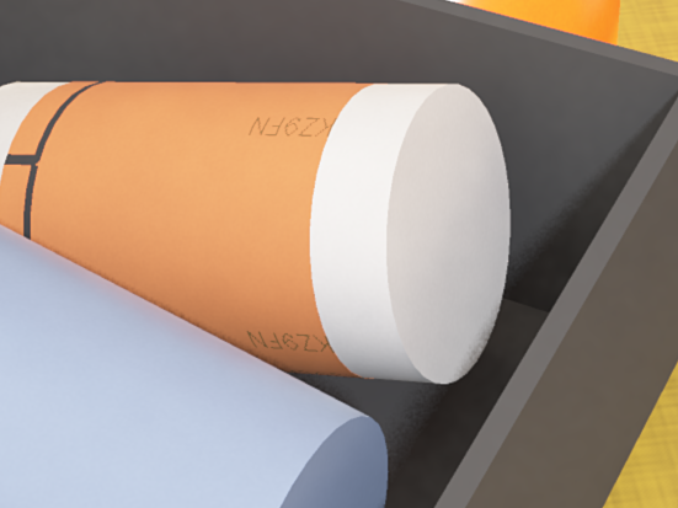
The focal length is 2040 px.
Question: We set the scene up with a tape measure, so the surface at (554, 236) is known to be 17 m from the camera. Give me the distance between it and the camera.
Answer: 17 m can't be right. It looks like about 0.422 m.

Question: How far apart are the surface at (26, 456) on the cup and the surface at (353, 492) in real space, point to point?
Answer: approximately 0.057 m

